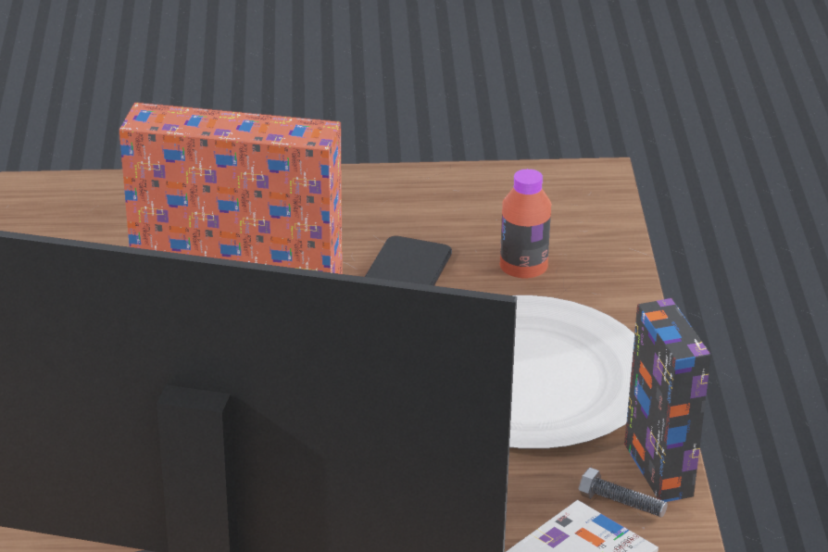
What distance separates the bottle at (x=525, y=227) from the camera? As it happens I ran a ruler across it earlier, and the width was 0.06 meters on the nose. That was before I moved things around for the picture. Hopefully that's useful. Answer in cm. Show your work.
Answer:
Physical size ~ 6.0 cm (your figure)
Opposite edges: (502, 222), (549, 224)
Apparent size = sqrt((549 - 502)**2 + (224 - 222)**2) = 47 px
Focal length ~ 2120 px
Distance from the camera = focal length * physical size / apparent size = 2120 * 6.0 / 47 = 270.6 cm
